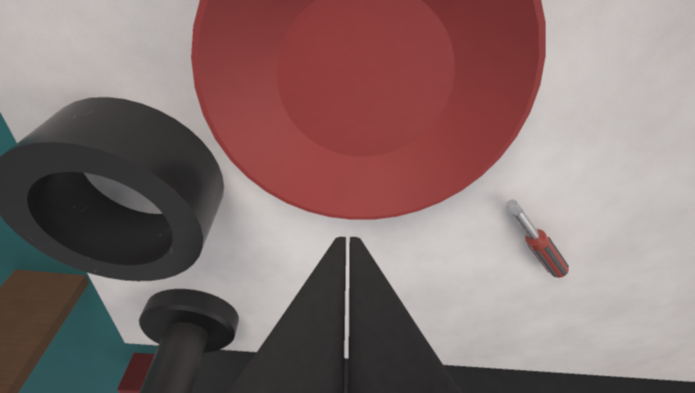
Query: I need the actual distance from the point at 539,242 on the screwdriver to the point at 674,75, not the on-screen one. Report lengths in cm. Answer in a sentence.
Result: The point at 539,242 on the screwdriver and the point at 674,75 are 12.8 cm apart.
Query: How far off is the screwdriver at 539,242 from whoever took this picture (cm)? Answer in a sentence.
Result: The depth of the screwdriver at 539,242 is 26.6 cm.
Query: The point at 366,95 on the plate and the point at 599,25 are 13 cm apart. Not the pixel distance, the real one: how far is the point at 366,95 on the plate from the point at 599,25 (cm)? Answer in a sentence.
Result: The vector from the point at 366,95 on the plate to the point at 599,25 has a length of 13 cm.
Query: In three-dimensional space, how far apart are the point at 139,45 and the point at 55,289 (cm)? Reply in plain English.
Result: Straight-line distance, the point at 139,45 to the point at 55,289: 186.9 cm.
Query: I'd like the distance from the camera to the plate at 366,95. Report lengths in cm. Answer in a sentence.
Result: Seen from the camera, the plate at 366,95 lies at a depth of 21.2 cm.
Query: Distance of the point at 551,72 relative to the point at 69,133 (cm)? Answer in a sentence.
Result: A string stretched from the point at 69,133 to the point at 551,72 would measure 26.9 cm.
